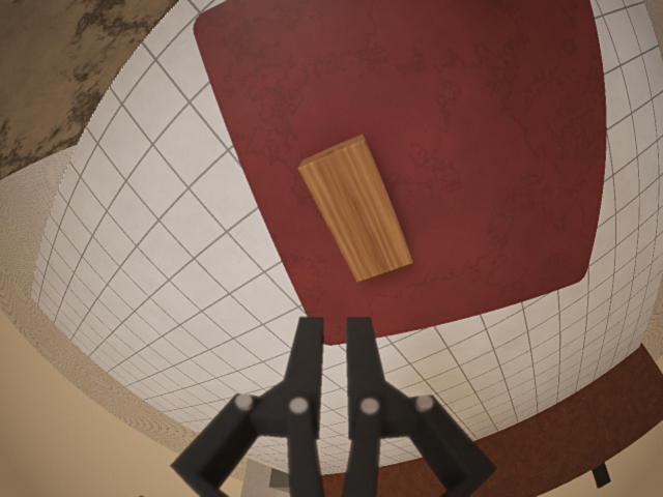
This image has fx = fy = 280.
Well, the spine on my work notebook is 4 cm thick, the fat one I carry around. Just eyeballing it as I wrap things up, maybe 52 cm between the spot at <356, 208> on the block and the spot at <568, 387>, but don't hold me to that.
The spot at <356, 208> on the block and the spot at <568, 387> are 61 cm apart.
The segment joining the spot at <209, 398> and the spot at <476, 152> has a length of 51 cm.
